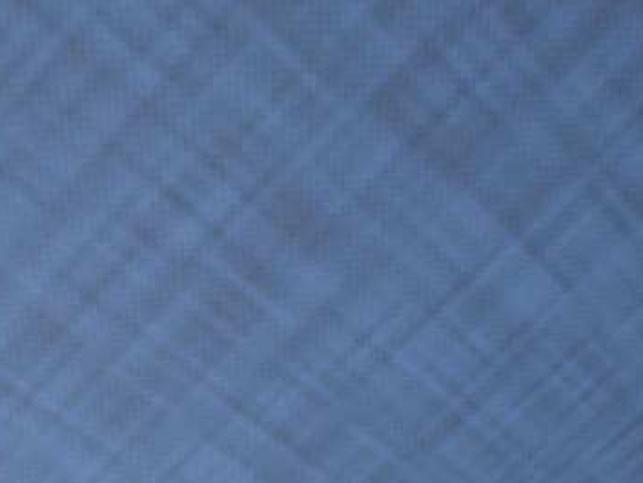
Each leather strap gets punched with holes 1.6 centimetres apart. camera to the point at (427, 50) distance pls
About 19.6 centimetres

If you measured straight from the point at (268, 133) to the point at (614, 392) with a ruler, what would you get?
About 12.8 centimetres

